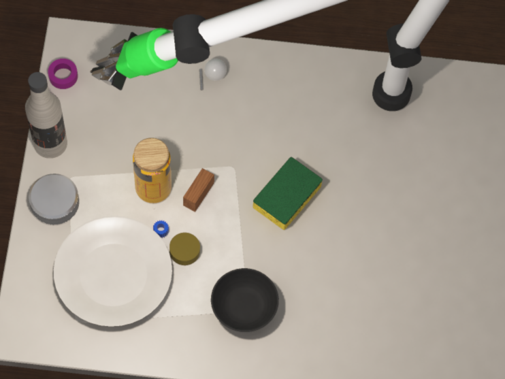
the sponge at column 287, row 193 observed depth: 257 cm
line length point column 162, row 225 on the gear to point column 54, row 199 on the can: 19 cm
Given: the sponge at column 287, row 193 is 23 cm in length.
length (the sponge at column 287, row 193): 23 cm
